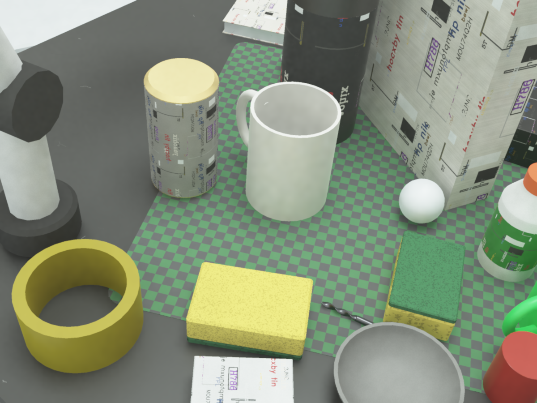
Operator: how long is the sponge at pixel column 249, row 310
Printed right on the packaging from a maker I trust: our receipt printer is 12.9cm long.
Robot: About 9.3cm.
